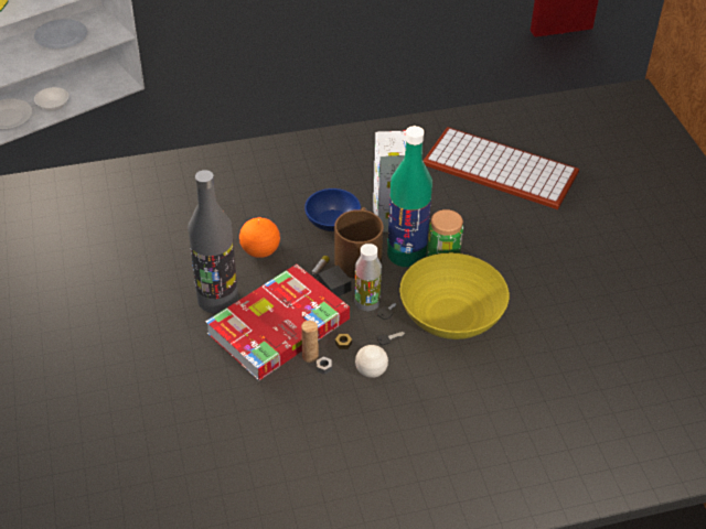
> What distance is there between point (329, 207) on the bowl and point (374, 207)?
Approximately 0.09 metres
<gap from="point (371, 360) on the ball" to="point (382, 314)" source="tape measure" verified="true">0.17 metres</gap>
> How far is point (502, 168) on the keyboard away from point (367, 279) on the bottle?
Approximately 0.52 metres
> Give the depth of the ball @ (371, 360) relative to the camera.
Approximately 2.01 metres
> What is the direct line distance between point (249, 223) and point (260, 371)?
Approximately 0.35 metres
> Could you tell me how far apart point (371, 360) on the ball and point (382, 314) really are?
0.17 metres
